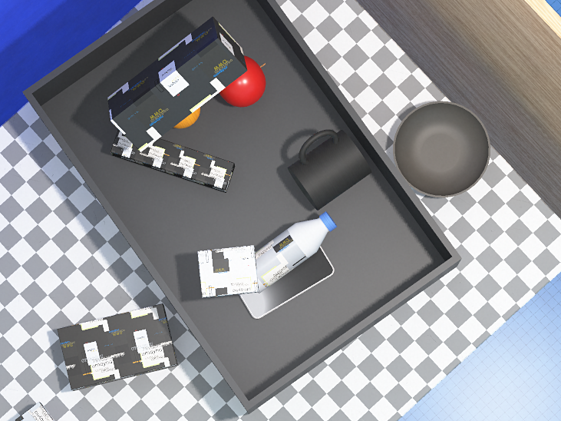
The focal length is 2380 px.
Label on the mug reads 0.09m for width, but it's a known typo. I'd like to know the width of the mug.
0.11m
